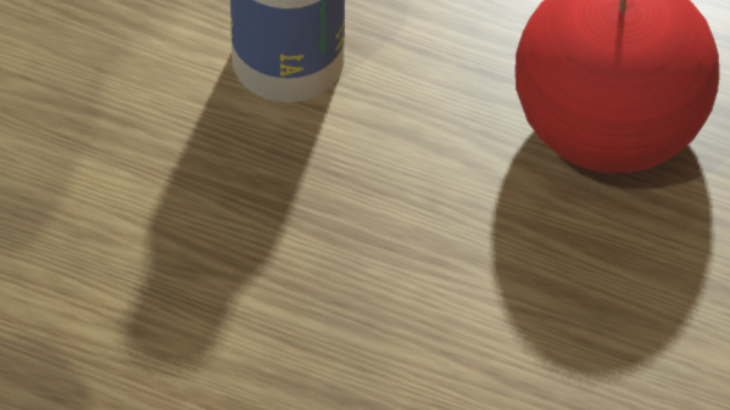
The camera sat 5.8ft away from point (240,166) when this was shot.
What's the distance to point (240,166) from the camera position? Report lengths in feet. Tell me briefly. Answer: 5.8ft, as you mentioned.
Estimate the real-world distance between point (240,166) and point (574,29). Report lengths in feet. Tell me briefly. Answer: Straight line: 0.5ft.
